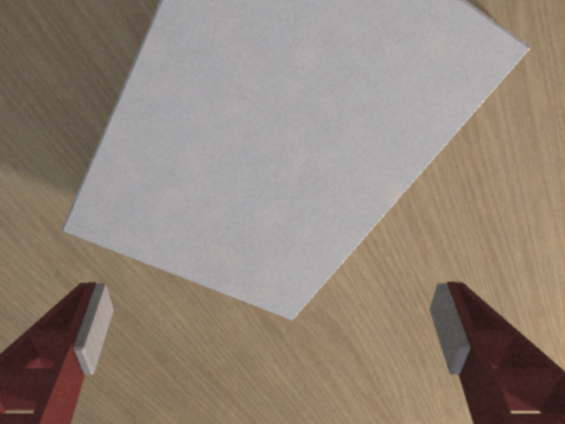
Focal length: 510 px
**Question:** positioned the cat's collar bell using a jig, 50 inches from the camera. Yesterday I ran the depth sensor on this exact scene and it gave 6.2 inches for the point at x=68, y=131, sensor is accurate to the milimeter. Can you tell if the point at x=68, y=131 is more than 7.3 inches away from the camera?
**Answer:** no

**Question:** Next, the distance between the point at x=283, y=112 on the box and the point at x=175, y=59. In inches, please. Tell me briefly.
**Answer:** Straight line: 1.2 inches.

